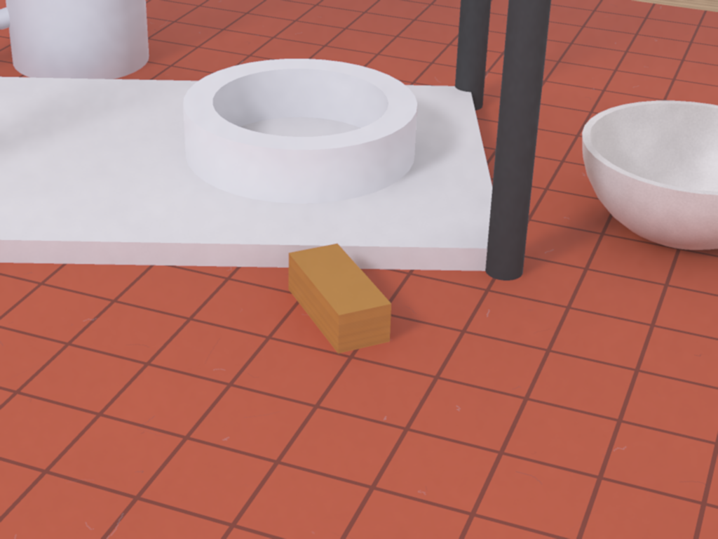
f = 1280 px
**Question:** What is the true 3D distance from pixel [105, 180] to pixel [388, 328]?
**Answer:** A string stretched from pixel [105, 180] to pixel [388, 328] would measure 156 mm.

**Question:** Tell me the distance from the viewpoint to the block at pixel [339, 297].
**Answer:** The camera depth at the block at pixel [339, 297] is 448 mm.

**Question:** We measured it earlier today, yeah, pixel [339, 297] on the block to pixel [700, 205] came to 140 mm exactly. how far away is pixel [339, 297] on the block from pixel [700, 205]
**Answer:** The vector from pixel [339, 297] on the block to pixel [700, 205] has a length of 140 mm.

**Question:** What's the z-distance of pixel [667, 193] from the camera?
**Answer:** The camera depth at pixel [667, 193] is 471 mm.

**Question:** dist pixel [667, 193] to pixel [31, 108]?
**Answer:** Going straight from pixel [667, 193] to pixel [31, 108] covers 292 mm.

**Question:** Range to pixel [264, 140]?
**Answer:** Pixel [264, 140] is at a depth of 507 mm.

